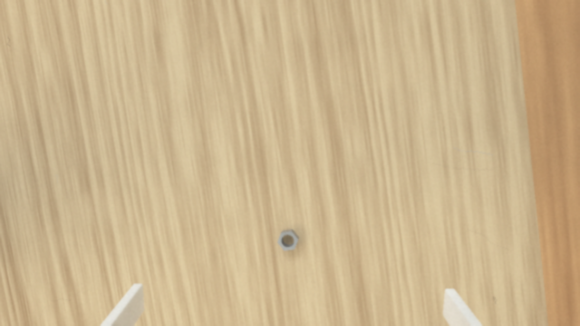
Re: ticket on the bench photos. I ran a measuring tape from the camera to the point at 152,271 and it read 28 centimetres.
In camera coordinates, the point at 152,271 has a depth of 28 centimetres.
